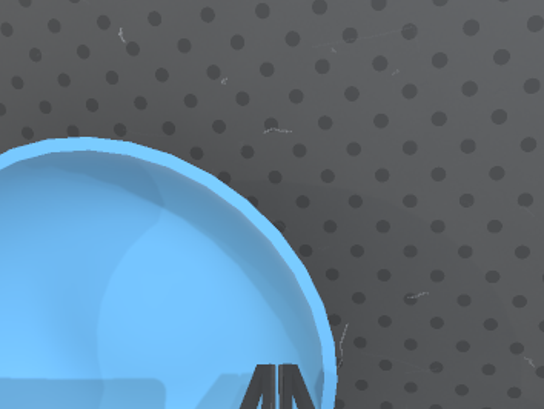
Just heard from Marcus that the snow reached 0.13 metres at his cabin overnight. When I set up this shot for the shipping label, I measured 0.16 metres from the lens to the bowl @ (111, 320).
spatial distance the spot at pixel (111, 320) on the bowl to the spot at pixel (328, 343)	0.063 metres.
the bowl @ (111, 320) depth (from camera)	0.16 metres.
